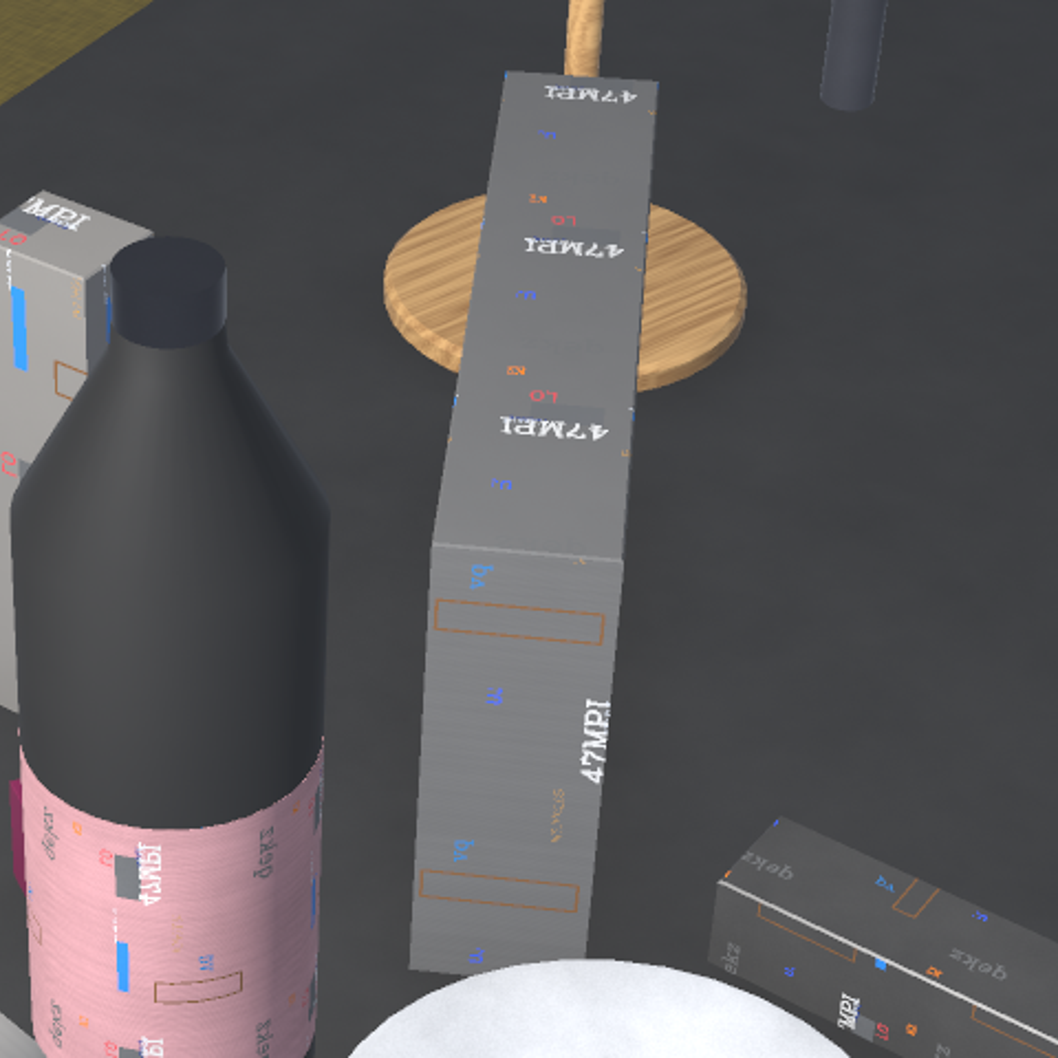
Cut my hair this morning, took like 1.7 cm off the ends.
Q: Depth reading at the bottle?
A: 84.3 cm
